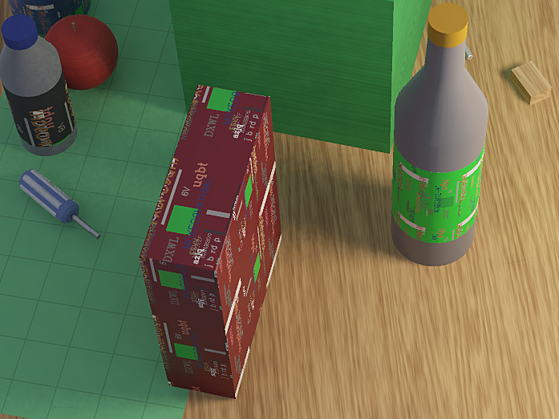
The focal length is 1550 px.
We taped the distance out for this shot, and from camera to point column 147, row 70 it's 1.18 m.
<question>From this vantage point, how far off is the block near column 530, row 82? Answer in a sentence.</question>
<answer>The depth is 1.14 m.</answer>
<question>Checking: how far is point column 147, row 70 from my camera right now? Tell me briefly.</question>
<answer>1.18 m, as you mentioned.</answer>
